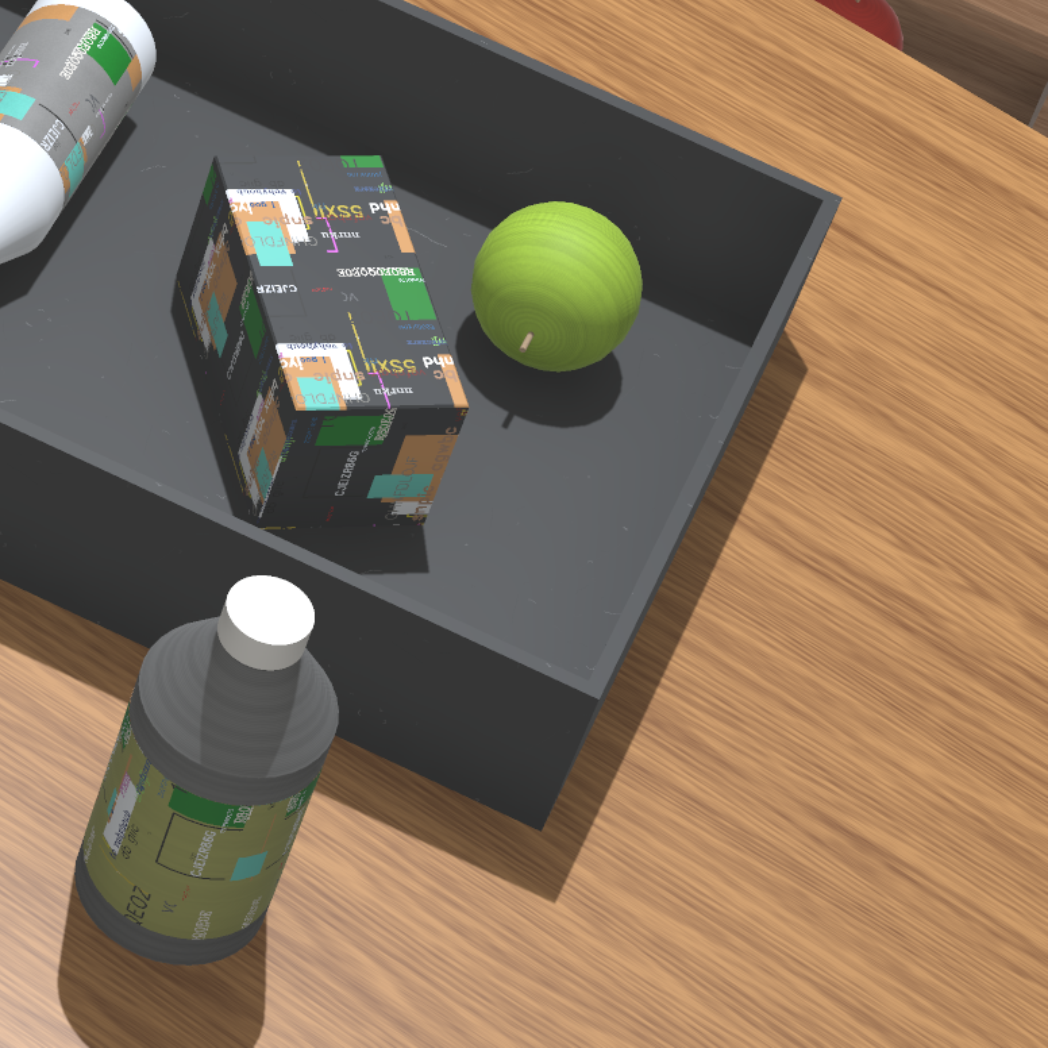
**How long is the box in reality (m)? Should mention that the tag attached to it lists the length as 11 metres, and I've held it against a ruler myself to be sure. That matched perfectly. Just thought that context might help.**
Roughly 0.15 metres. The 11 metres figure must have the wrong number or unit.

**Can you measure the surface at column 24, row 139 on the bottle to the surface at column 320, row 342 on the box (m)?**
0.15 metres

